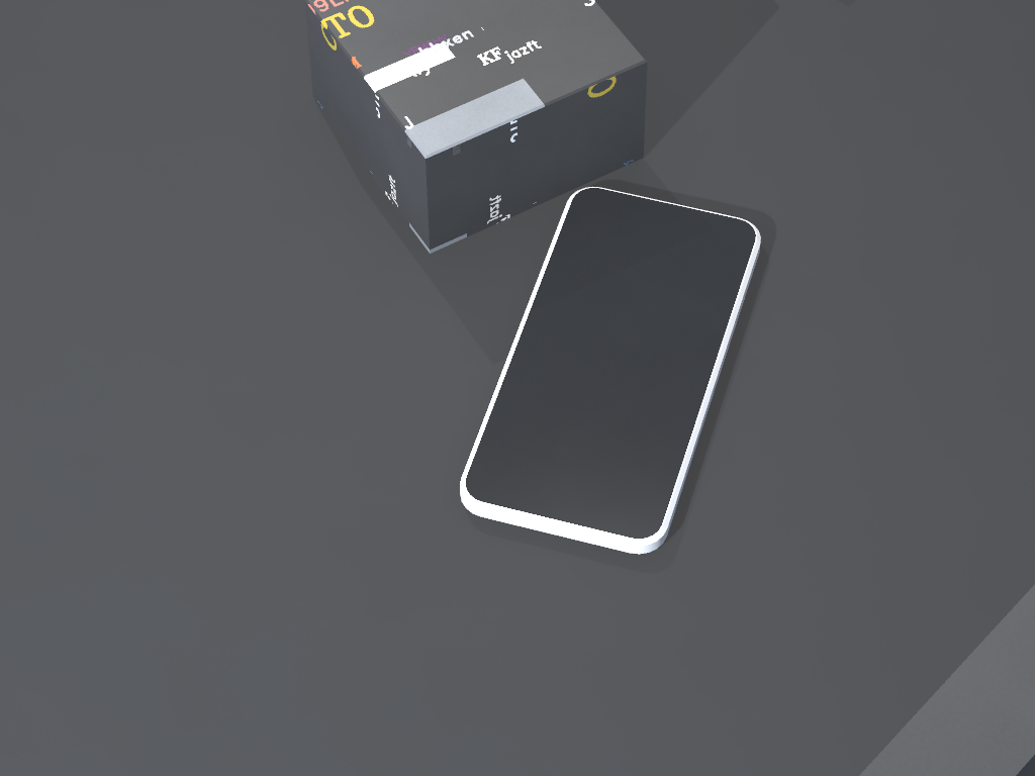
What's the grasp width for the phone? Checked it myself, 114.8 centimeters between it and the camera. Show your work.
Depth ≈ 114.8 cm, as given
Endpoints: (516, 336), (711, 400)
Size in the image = √((711 - 516)² + (400 - 336)²) = 205 px
Focal length ≈ 2940 px
Physical size = depth · size in the image / focal length = 114.8 · 205 / 2940 = 8.0 cm
